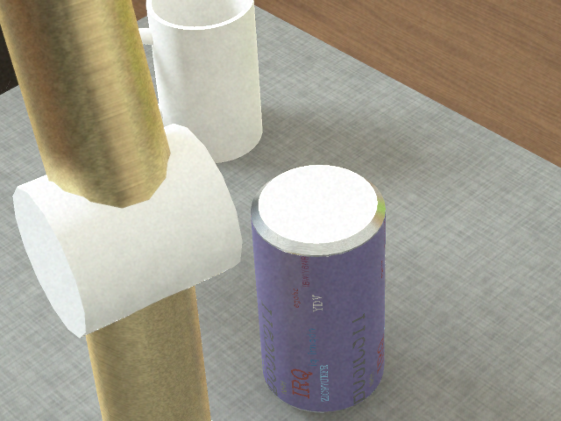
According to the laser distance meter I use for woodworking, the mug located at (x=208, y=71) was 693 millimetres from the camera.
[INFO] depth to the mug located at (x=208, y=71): 693 millimetres
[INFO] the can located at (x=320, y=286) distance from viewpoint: 543 millimetres
